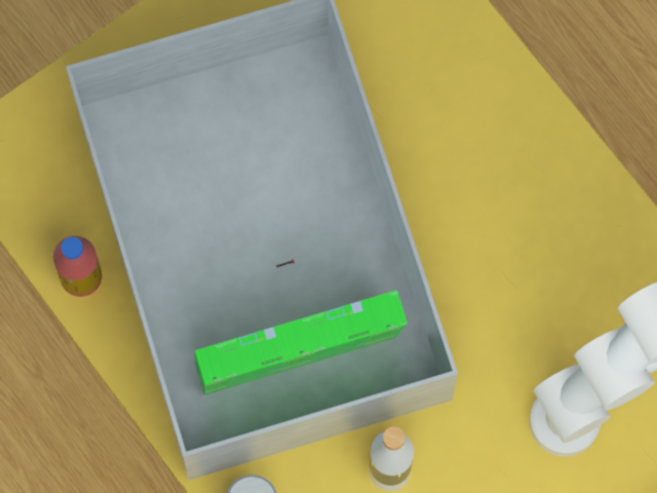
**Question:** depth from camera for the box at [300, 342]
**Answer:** 379 cm.

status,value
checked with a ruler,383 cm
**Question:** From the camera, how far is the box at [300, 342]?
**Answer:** 383 cm.

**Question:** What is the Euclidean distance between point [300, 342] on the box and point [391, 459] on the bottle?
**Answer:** 21 cm.

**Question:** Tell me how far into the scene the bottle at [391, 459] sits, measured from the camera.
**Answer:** 382 cm.

